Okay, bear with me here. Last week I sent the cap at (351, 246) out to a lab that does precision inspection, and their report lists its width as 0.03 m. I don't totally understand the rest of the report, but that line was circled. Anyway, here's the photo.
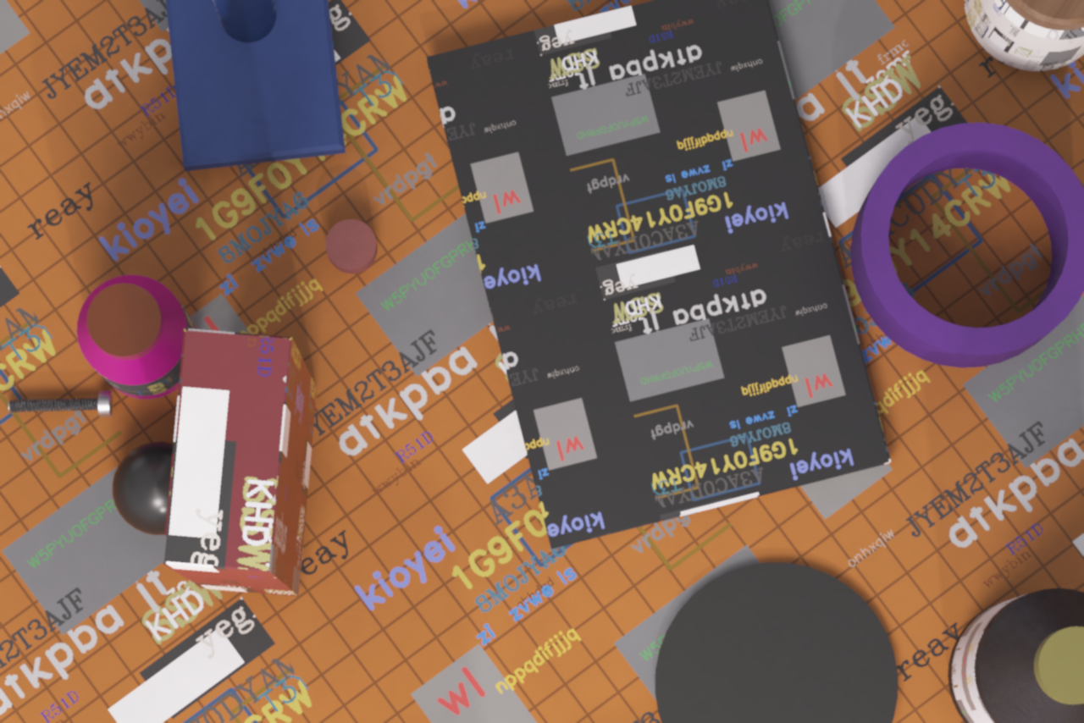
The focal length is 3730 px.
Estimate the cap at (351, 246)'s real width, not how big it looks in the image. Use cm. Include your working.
Physical span = 3.0 cm (your figure)
Answer: 3.0 cm
